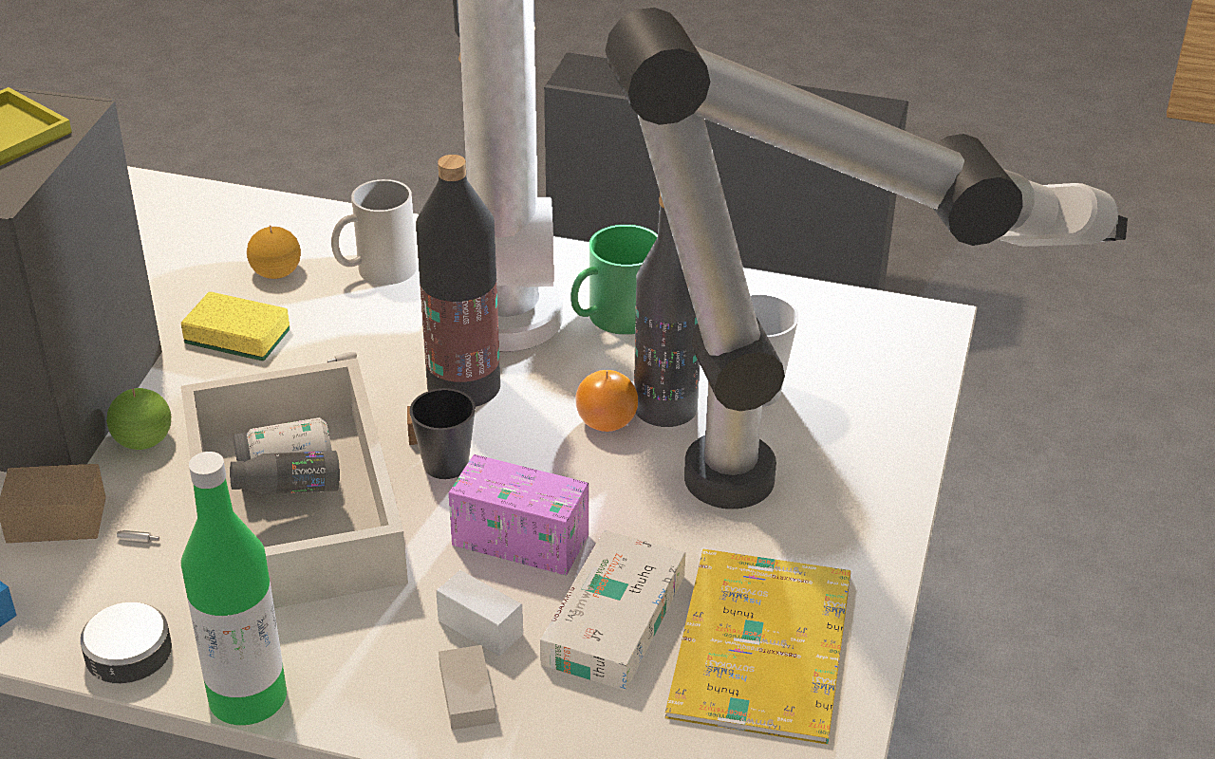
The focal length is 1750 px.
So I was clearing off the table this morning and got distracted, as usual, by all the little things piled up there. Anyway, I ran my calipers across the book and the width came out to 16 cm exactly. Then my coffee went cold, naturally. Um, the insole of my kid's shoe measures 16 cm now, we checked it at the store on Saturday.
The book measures 16 cm across.
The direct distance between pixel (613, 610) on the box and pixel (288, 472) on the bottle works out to 39 cm.
